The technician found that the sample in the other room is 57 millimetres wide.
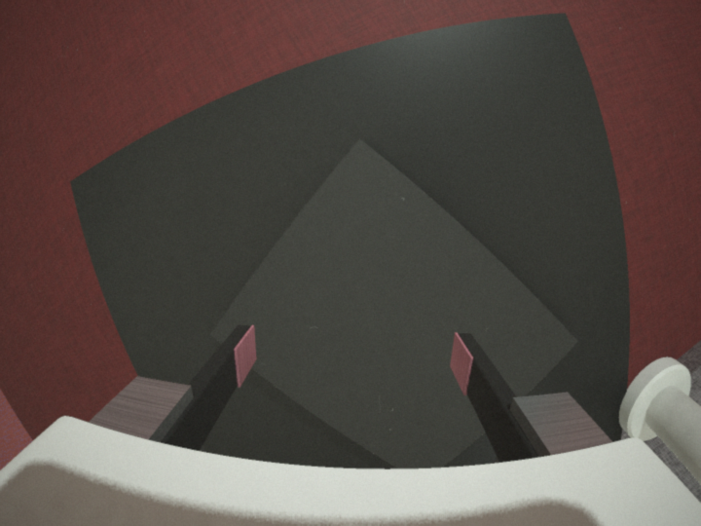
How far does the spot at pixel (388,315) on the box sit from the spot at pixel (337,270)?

roughly 46 millimetres

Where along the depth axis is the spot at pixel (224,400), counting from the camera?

Somewhere near 92 millimetres.

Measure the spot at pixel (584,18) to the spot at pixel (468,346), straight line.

I get 282 millimetres.

